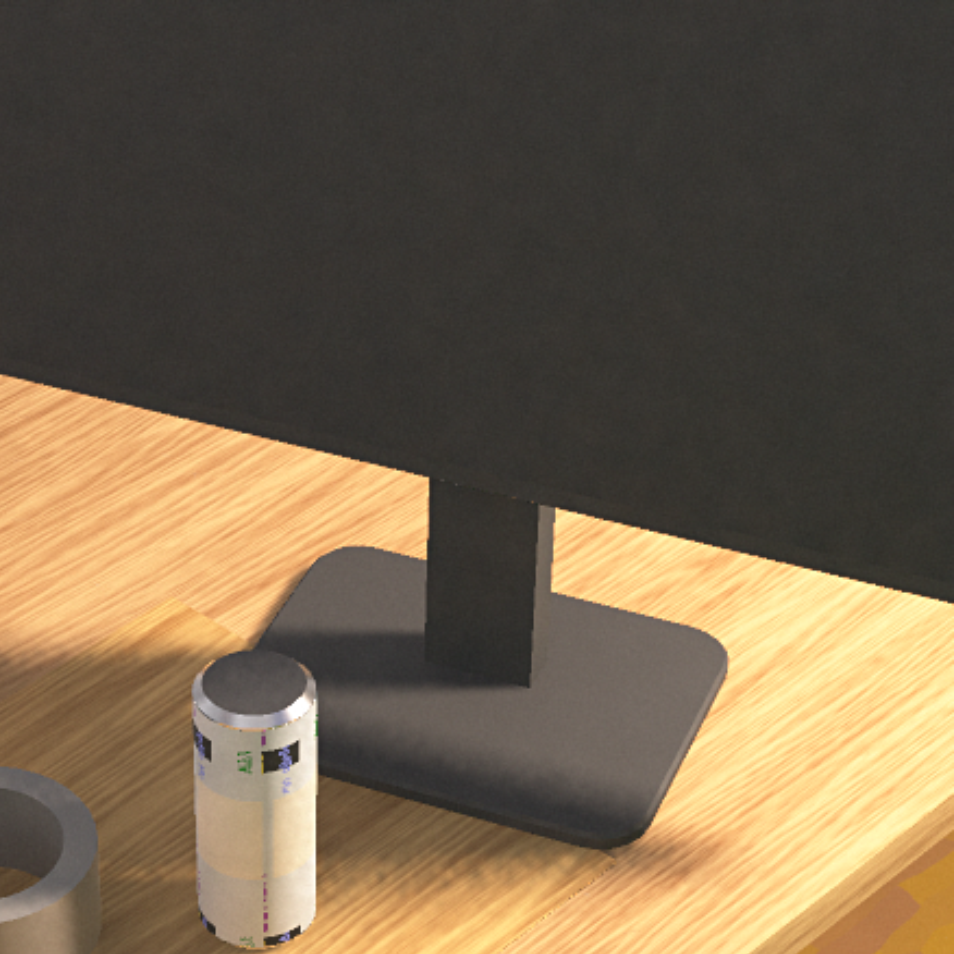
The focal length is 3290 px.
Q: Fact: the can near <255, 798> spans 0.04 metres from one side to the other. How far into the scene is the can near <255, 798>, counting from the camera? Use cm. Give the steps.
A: Real size = 4.0 cm (given)
Edge pixels: (197, 799), (314, 799)
Size in the image = 314 − 197 = 117 px
Depth = focal length × real size ÷ size in the image = 3290 × 4.0 ÷ 117 = 112.5 cm
